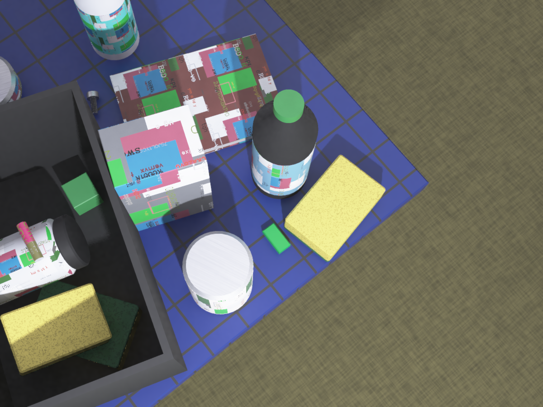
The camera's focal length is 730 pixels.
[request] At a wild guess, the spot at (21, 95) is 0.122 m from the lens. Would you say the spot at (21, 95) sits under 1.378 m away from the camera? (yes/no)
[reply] yes
